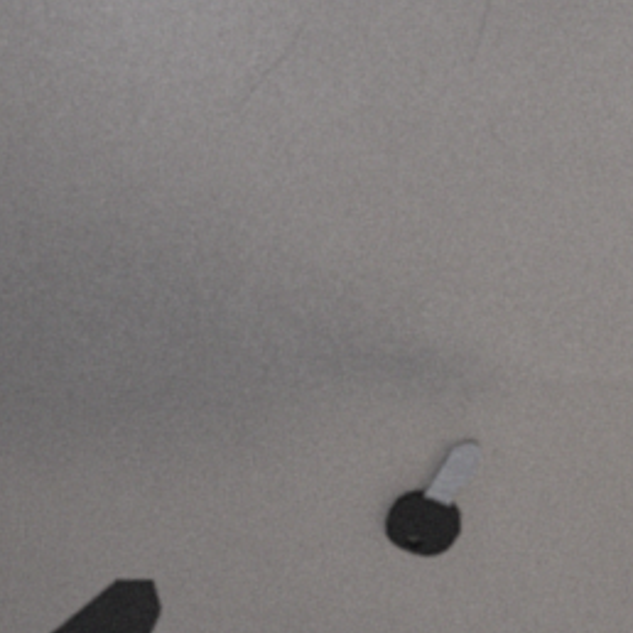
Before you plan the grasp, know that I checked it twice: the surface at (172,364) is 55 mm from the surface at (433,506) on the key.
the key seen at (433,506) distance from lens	132 mm
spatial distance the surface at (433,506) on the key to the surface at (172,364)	55 mm
